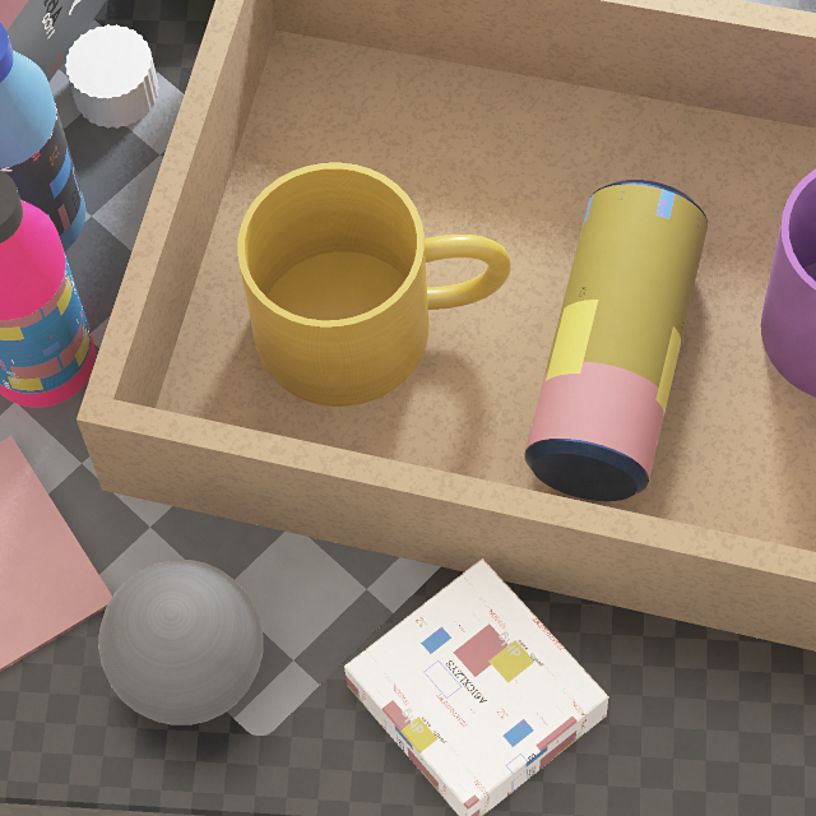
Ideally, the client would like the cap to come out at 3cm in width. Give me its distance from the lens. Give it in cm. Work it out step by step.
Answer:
Real size ≈ 4.0 cm
Endpoints: (70, 86), (153, 66)
Size in pixels = √((153 - 70)² + (86 - 66)²) = 85 px
Focal length ≈ 2490 px
Distance = focal length × real size / size in pixels = 2490 × 4.0 / 85 = 117.2 cm
